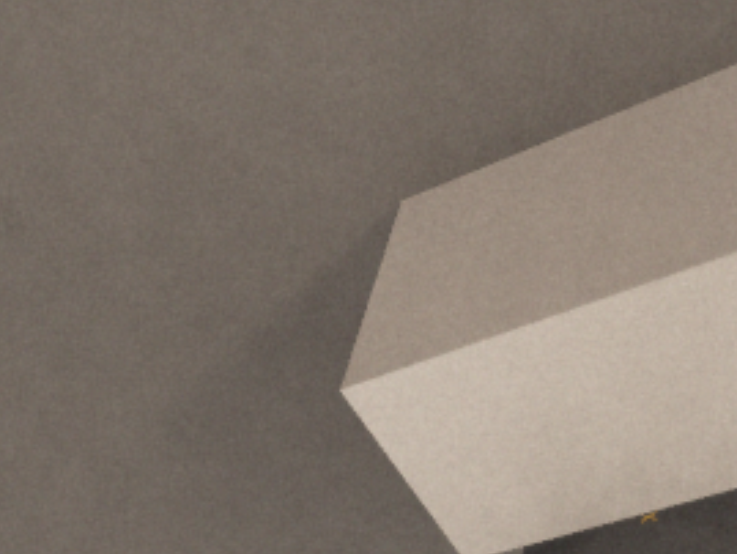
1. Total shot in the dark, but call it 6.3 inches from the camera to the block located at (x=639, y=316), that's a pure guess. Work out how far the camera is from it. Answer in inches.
5.4 inches
